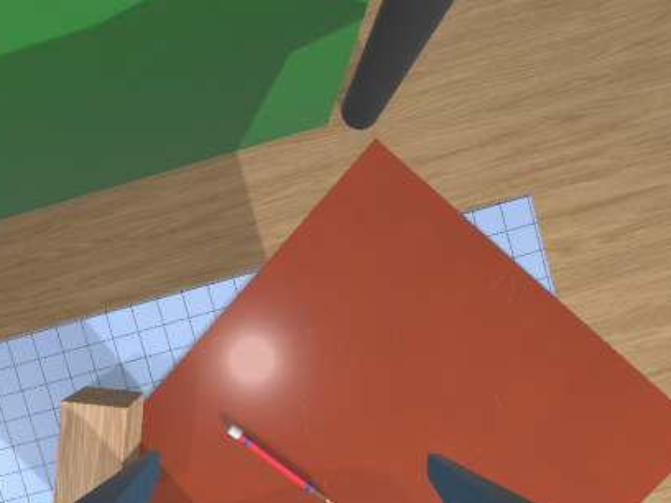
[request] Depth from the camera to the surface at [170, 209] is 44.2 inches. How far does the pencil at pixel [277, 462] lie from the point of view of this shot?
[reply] roughly 13.6 inches
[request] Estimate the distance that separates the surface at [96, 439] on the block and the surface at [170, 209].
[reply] roughly 35.1 inches
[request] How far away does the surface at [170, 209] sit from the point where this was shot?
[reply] 44.2 inches
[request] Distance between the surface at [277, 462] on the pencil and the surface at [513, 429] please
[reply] roughly 7.1 inches
